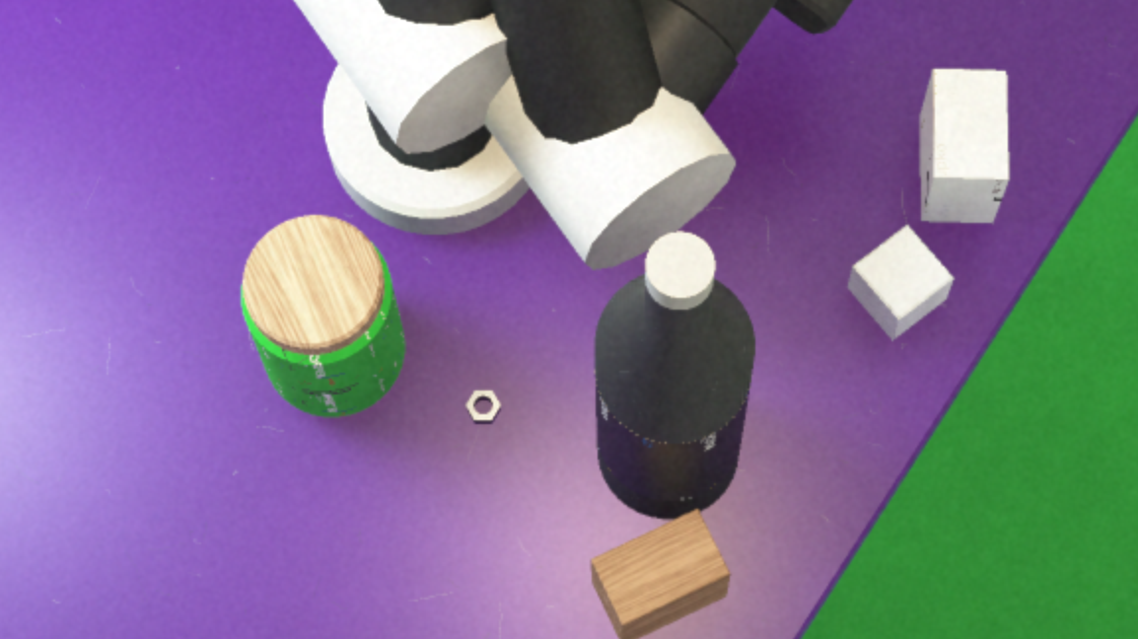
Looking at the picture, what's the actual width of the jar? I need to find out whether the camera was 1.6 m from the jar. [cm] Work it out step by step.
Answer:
Depth ≈ 135.2 cm
Endpoints: (254, 339), (392, 293)
Apparent size = sqrt((392 - 254)^2 + (339 - 293)^2) = 145 px
Focal length ≈ 2710 px
Actual size = depth * apparent size / focal length = 135.2 * 145 / 2710 = 7.2 cm
